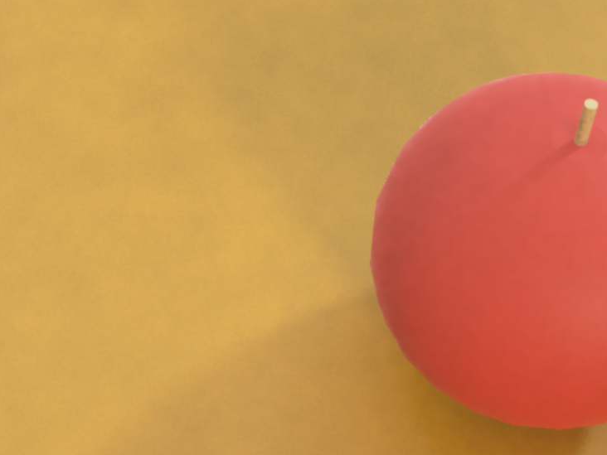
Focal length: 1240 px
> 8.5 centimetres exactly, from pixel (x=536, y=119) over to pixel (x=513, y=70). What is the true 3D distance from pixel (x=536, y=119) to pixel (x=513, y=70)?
According to the information above, 8.5 centimetres.
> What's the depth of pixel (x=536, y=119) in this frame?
18.8 centimetres from the camera.
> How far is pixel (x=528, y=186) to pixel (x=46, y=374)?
It comes to 9.5 centimetres.
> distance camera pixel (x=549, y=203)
17.9 centimetres from the camera.
